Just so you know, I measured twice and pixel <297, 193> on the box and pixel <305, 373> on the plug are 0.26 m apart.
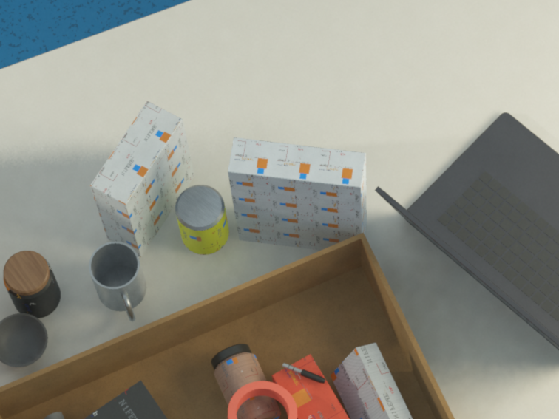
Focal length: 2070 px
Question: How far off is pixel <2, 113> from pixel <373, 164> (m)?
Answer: 0.59 m

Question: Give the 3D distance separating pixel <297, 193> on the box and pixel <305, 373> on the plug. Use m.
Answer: 0.26 m

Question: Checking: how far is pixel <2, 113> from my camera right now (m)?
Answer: 3.25 m

